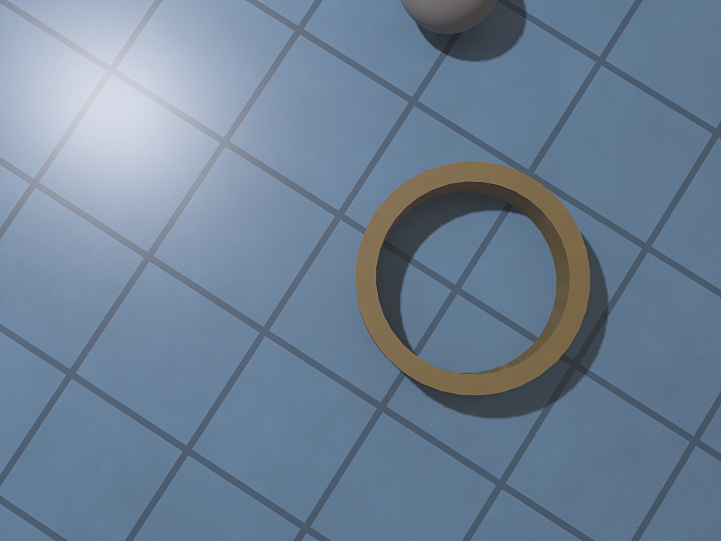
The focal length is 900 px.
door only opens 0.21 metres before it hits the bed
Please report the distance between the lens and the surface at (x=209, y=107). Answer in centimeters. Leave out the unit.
38.4
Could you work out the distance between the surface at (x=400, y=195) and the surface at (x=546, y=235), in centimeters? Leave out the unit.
6.5
